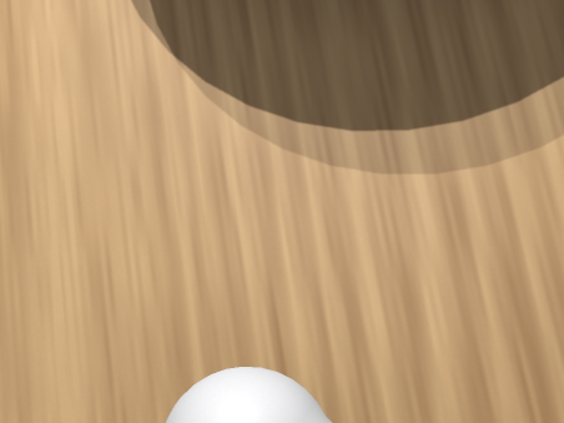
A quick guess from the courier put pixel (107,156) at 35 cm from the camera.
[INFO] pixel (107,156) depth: 28 cm
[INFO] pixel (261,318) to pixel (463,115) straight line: 8.8 cm
